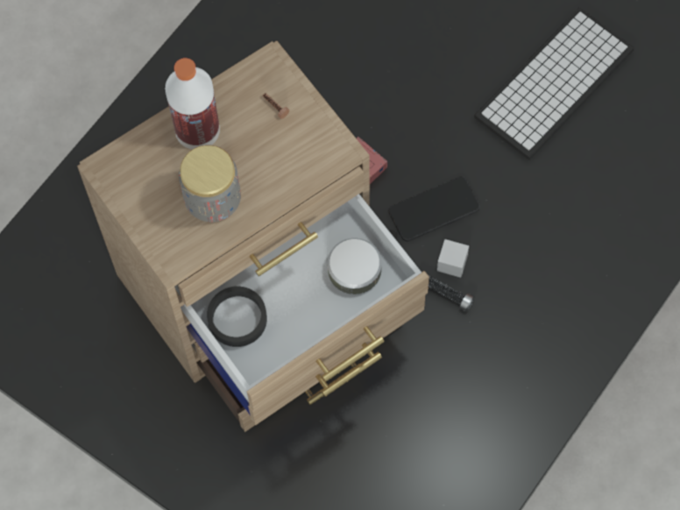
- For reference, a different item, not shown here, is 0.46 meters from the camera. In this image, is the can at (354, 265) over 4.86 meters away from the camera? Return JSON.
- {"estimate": false}
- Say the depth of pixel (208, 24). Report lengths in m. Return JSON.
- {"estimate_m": 3.17}
